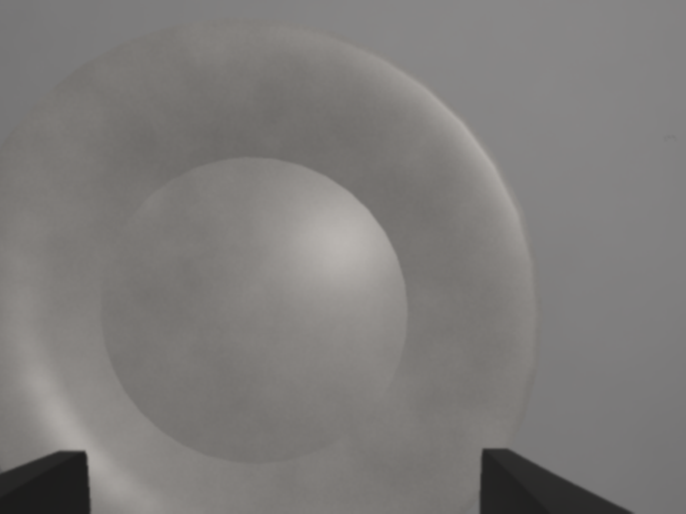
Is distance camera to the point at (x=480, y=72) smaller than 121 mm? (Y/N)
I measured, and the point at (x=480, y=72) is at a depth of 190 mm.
N

